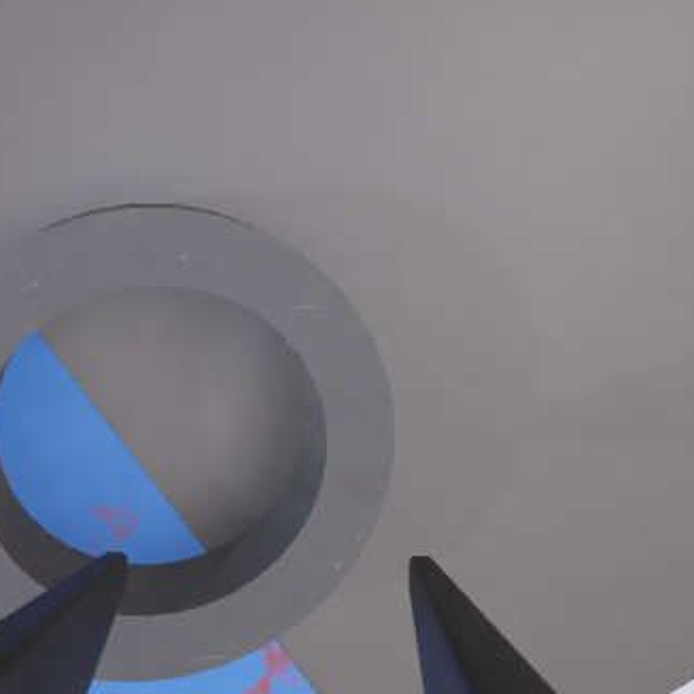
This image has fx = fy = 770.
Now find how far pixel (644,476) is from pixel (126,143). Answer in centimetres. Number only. 17.4
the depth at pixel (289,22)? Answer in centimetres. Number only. 18.1
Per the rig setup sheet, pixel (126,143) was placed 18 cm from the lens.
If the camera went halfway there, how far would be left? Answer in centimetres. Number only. 9
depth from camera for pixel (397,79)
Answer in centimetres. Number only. 19.3
